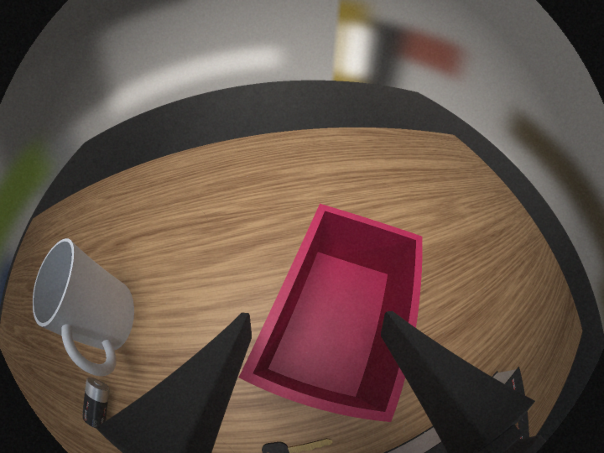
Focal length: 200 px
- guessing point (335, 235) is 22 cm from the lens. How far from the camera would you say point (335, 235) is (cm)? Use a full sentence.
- Seen from the camera, point (335, 235) lies at a depth of 16 cm.
